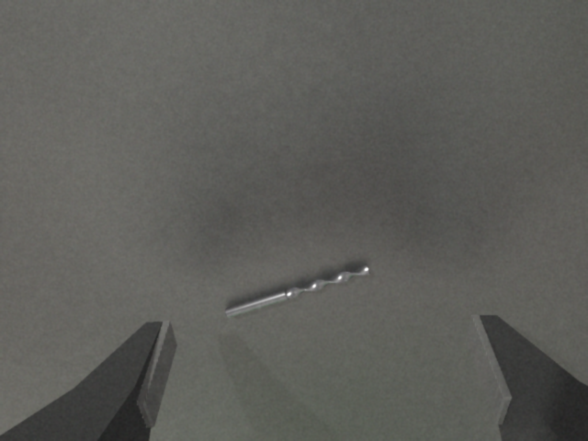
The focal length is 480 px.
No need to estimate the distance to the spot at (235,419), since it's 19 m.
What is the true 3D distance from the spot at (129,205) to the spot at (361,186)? 6.7cm
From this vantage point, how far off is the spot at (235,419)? I think there's been a mix-up: it looks like 19.3cm, not 19 m.
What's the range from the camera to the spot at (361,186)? 13.3cm
